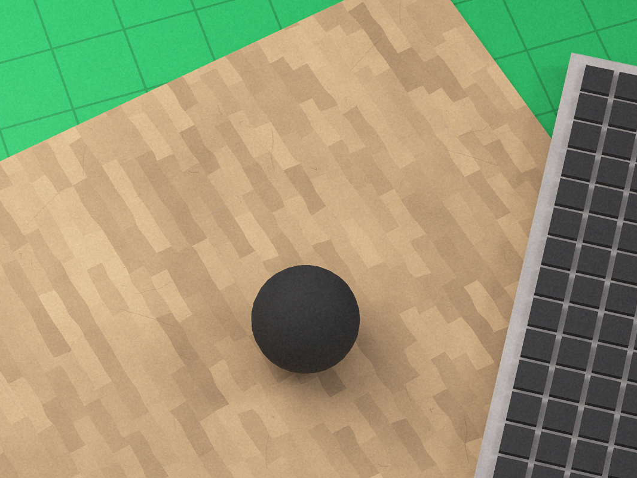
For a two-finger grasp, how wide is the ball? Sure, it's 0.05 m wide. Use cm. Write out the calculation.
Actual size ≈ 5.0 cm (your figure)
There's nothing to calculate: the width is 5.0 cm.
